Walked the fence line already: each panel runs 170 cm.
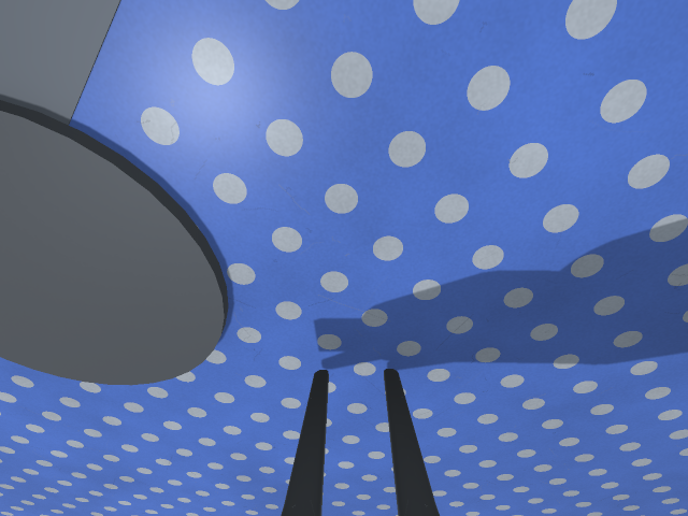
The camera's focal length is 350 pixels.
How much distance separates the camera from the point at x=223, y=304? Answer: 9.5 cm
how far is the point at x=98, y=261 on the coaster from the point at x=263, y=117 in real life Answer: 5.7 cm
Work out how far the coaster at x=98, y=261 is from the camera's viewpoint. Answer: 8.7 cm
